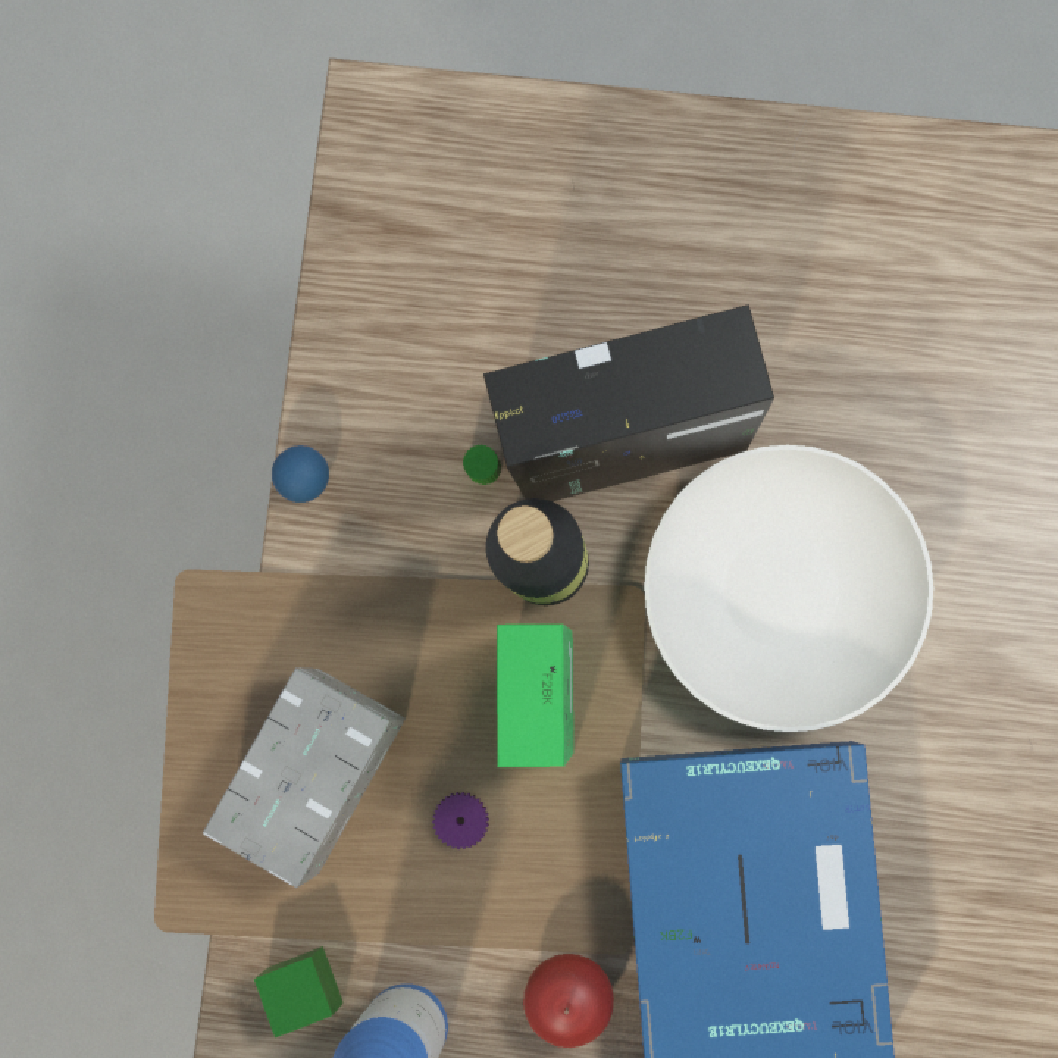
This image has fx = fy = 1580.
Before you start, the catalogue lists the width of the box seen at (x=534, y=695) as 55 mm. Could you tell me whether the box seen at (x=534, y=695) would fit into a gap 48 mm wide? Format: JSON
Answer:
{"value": false}
